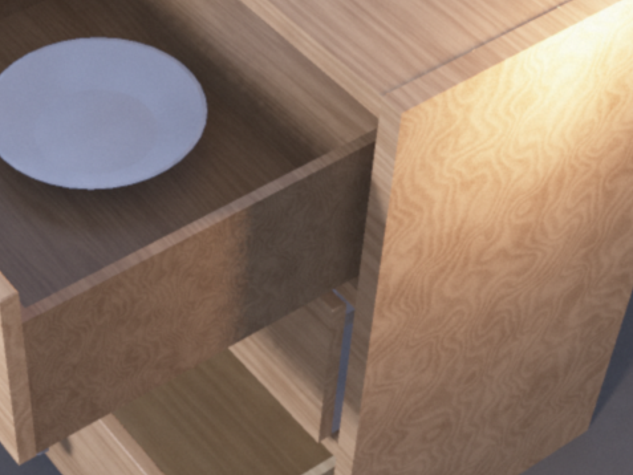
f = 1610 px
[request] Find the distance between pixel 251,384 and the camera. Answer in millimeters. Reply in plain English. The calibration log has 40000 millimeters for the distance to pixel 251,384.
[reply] About 1395 millimeters, going by the photo. Is 40000 millimeters a typo?
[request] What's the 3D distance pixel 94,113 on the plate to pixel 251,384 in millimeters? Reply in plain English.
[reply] Around 357 millimeters.
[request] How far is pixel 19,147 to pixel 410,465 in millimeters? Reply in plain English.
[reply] Just about 381 millimeters.
